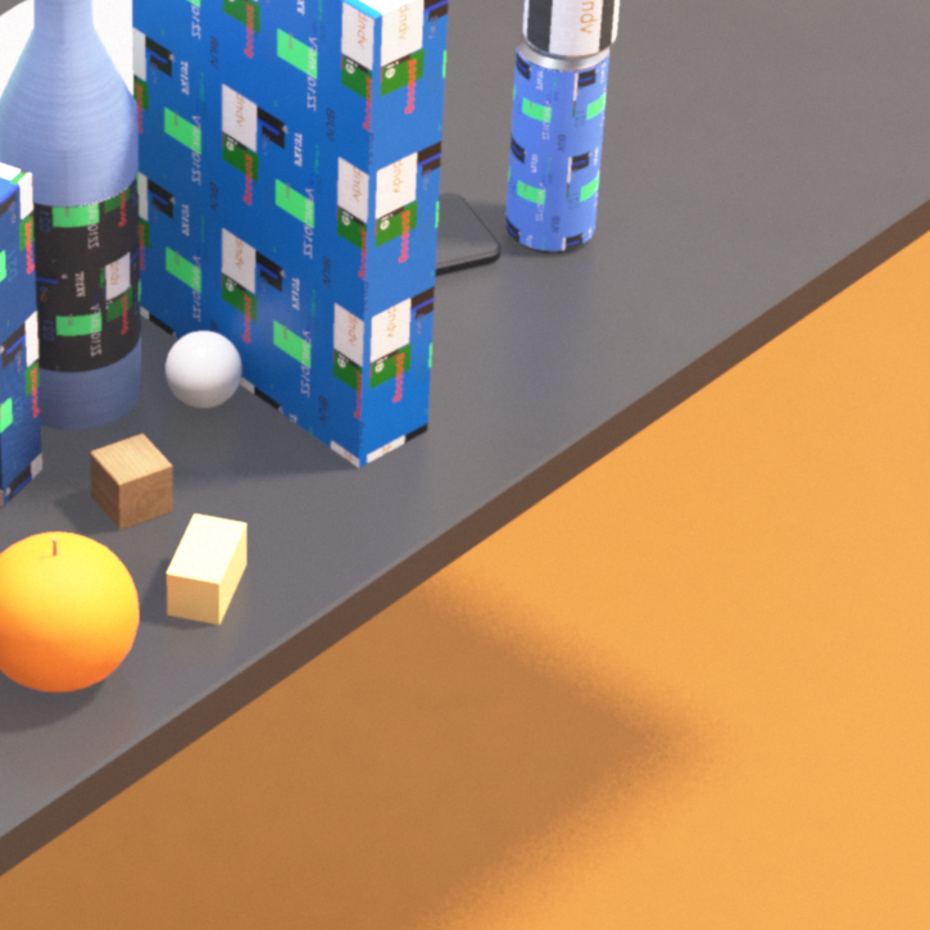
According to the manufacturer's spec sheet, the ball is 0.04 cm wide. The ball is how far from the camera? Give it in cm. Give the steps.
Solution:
0.04 cm can't be right, so I'll go by the picture.
Actual size ~ 4.1 cm
Edge pixels: (166, 369), (240, 369)
Size in the image = 240 - 166 = 74 px
Focal length ~ 3560 px
Depth = focal length * actual size / size in the image = 3560 * 4.1 / 74 = 197.2 cm
